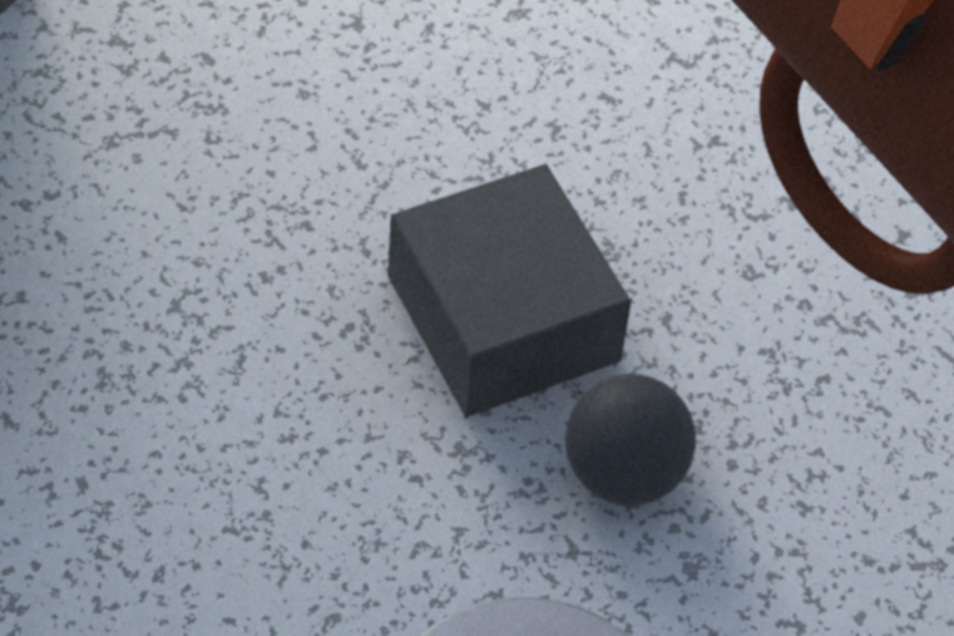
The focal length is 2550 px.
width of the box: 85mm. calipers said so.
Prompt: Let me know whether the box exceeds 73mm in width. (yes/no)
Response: Yes

